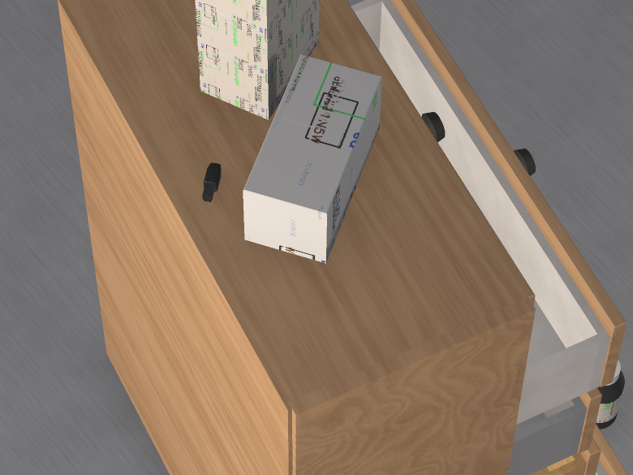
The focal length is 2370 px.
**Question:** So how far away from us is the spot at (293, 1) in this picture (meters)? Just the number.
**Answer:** 1.86

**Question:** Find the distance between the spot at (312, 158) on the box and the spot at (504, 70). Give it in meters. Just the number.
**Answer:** 0.93

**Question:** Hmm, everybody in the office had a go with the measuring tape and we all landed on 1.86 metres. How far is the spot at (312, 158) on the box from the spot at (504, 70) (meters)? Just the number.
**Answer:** 1.86

